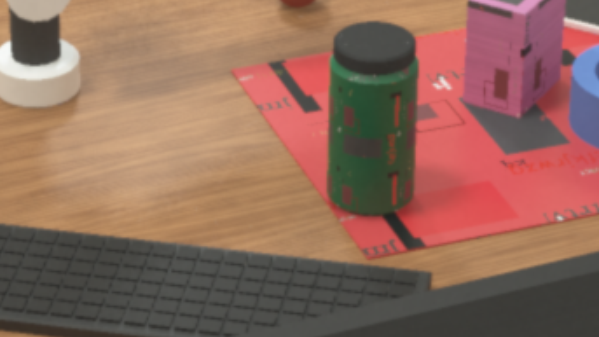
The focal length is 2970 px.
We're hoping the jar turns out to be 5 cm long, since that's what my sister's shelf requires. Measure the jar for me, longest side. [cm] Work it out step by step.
Distance from the camera ~ 234.6 cm
Edges: (370, 215), (374, 22)
Apparent size = sqrt((374 - 370)**2 + (215 - 22)**2) = 193 px
Actual size = distance from the camera * apparent size / focal length = 234.6 * 193 / 2970 = 15.2 cm
